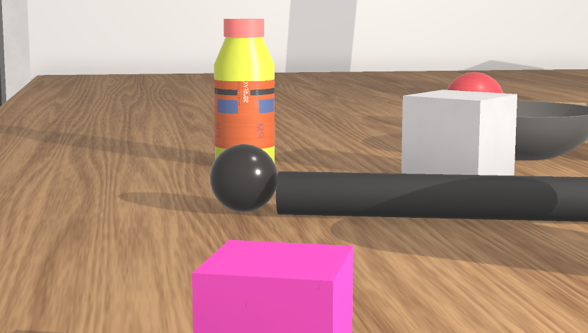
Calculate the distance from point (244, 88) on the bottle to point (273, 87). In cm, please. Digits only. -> 2.7
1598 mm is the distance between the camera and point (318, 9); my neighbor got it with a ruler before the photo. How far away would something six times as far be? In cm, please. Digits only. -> 958.8
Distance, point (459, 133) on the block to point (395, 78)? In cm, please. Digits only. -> 88.8
